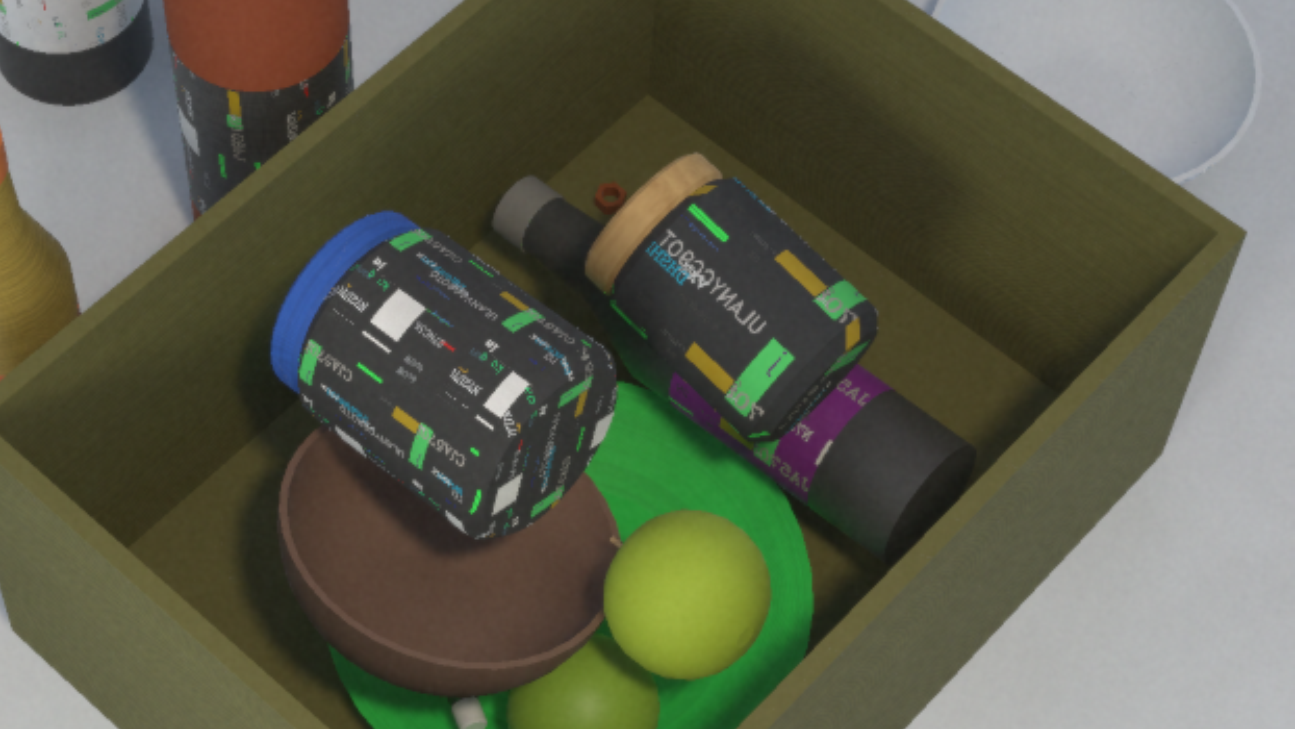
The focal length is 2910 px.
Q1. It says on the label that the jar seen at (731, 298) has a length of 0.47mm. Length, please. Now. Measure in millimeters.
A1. It looks closer to 111mm, so I'd double-check that 0.47mm.

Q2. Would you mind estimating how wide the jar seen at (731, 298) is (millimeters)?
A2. approx. 71mm

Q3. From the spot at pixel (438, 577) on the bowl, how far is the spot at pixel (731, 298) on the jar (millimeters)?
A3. approx. 164mm

